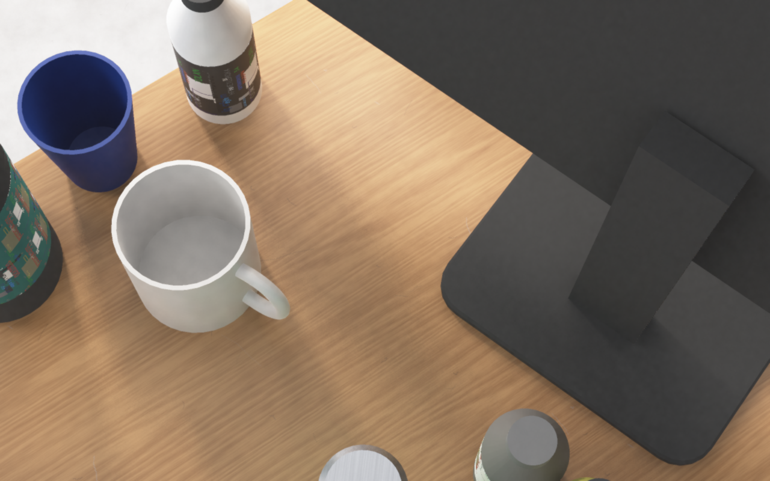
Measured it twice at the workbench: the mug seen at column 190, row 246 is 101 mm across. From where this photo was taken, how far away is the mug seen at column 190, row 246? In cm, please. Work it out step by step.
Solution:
Physical span = 10.1 cm (your figure)
Edges: (131, 278), (253, 228)
Span in pixels = √((253 - 131)² + (278 - 228)²) = 132 px
Focal length ≈ 1410 px
Distance = focal length · physical span / span in pixels = 1410 · 10.1 / 132 = 107.9 cm
